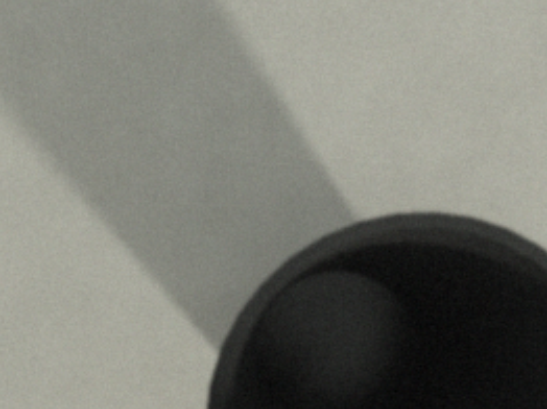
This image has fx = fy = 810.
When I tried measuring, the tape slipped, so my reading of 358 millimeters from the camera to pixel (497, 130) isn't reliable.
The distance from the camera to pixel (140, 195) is 264 millimeters.
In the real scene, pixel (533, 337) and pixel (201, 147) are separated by 125 millimeters, point to point.
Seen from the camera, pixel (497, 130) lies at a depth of 274 millimeters.
